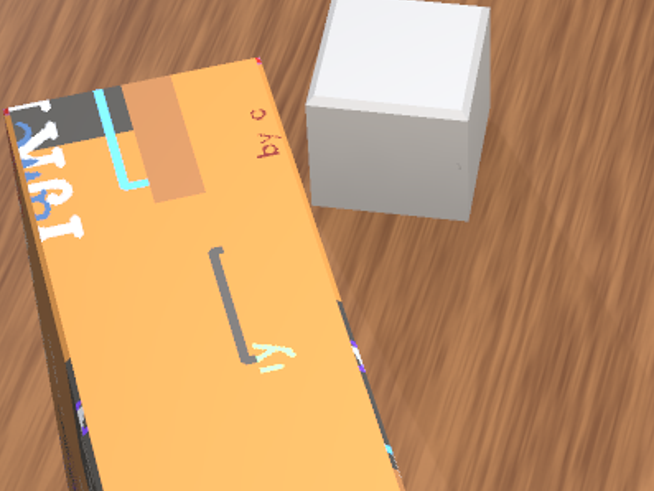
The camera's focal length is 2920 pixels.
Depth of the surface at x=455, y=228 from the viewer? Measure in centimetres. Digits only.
54

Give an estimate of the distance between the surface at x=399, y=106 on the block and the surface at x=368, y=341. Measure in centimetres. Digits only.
4

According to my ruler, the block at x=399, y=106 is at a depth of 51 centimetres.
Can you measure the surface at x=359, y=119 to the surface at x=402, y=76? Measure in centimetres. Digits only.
1

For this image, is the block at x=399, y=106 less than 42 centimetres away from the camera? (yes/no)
No.

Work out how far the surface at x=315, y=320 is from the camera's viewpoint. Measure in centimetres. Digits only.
40

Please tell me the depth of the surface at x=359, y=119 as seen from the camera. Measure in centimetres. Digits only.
51

